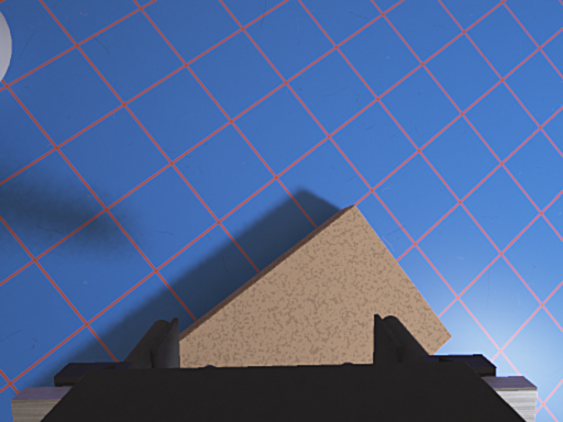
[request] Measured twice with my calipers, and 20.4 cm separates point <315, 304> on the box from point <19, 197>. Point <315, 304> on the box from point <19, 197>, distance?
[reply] 20.4 cm
